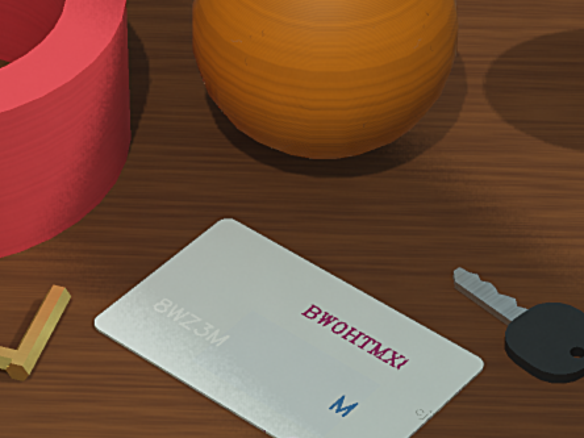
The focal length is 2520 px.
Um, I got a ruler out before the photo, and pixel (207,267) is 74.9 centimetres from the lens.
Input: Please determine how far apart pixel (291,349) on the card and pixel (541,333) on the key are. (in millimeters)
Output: 72
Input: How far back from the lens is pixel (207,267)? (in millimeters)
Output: 749
